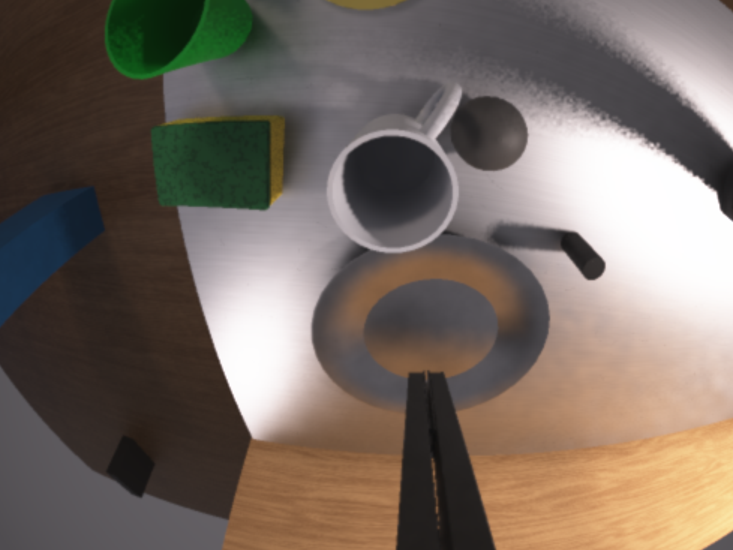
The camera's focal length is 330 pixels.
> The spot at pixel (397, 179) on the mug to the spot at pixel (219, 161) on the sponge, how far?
144 mm.
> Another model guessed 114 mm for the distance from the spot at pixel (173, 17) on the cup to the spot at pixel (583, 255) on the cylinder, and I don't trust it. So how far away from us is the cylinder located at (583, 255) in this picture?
244 mm.
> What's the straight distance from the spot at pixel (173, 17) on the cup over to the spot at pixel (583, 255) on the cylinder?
393 mm.
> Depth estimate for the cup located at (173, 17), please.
179 mm.
